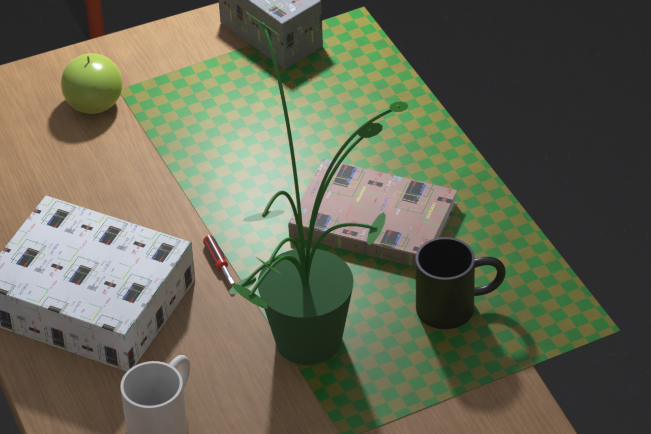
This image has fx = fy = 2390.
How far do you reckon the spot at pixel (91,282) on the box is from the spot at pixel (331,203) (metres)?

0.32 m

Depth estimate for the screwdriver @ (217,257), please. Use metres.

2.79 m

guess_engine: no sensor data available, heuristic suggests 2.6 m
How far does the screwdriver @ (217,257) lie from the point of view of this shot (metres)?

2.79 m

